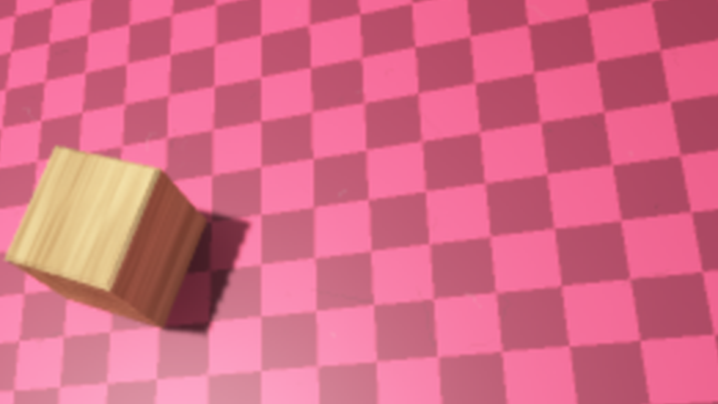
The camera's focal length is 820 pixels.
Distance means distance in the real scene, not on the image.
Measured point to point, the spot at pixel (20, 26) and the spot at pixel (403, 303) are 18 centimeters apart.
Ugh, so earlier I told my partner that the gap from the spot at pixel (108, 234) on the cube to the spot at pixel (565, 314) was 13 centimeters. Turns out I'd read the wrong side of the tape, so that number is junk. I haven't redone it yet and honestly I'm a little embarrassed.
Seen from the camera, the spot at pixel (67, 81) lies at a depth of 28 centimeters.
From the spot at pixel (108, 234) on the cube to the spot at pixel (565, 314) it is 12 centimeters.
